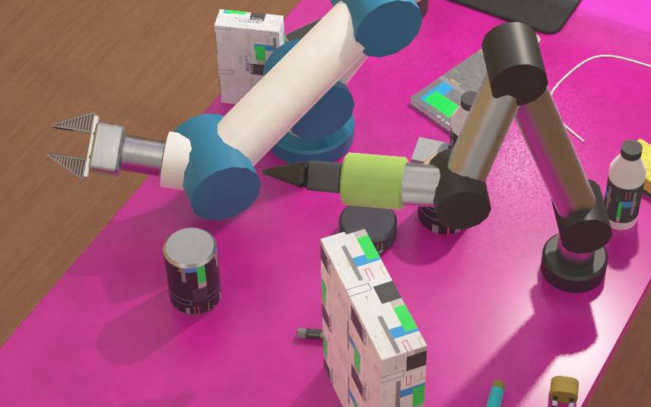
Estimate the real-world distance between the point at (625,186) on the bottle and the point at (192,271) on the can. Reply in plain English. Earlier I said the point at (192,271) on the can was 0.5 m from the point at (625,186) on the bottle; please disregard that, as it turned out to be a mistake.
Just about 0.63 m.

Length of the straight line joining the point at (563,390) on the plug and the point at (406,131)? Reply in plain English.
roughly 0.55 m

